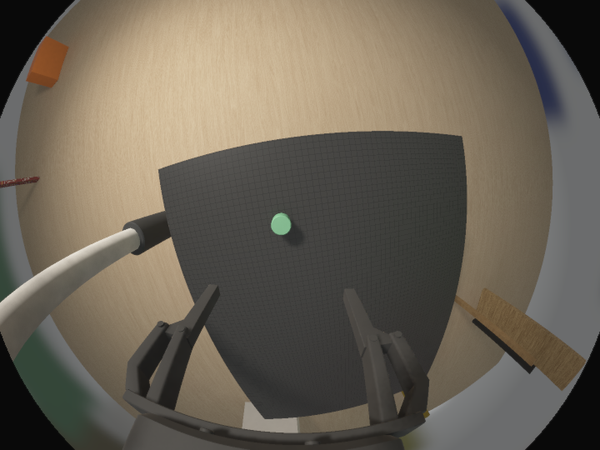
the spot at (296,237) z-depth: 16.9 in
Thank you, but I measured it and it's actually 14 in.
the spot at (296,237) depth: 14 in
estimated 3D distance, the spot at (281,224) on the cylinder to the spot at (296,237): 1.9 in
